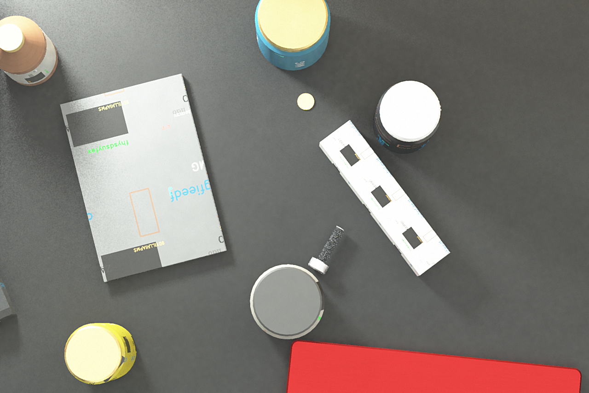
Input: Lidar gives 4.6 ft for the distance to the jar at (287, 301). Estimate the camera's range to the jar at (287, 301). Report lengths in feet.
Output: The depth is 4.6 ft.
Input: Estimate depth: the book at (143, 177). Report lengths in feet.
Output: That's 5 ft.
